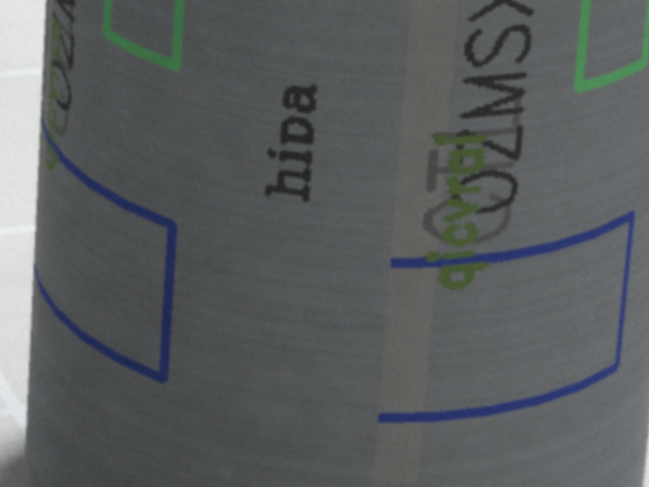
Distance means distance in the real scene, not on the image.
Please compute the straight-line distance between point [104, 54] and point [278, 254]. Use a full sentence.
The direct distance between point [104, 54] and point [278, 254] works out to 1.2 in.

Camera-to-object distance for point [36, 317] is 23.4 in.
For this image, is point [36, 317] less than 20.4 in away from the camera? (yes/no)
no

